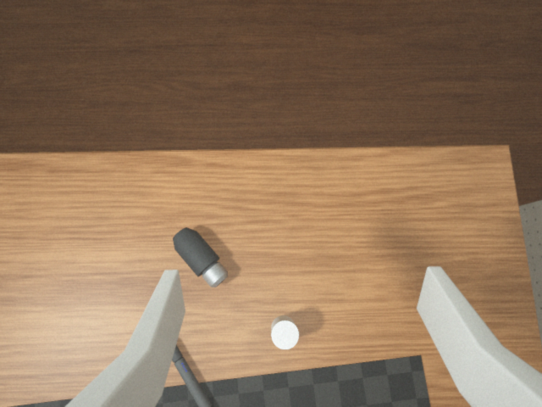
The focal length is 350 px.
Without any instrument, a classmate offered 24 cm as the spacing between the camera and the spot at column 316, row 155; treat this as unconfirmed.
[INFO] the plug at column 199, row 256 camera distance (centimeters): 24
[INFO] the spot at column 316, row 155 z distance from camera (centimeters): 28
